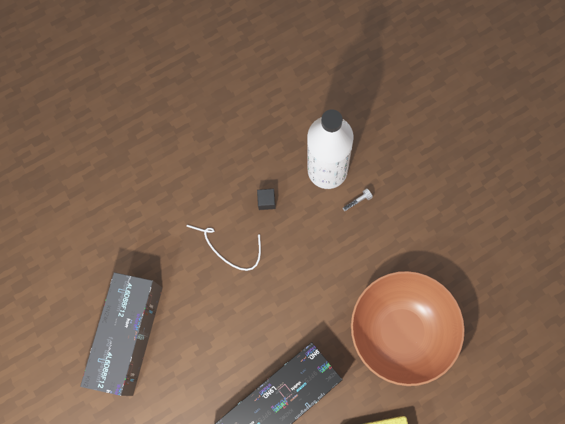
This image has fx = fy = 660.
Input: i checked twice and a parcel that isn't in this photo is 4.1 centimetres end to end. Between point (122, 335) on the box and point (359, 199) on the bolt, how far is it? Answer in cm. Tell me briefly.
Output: About 44 centimetres, straight-line.
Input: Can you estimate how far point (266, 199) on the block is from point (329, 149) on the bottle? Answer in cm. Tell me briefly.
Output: Approximately 17.5 centimetres.
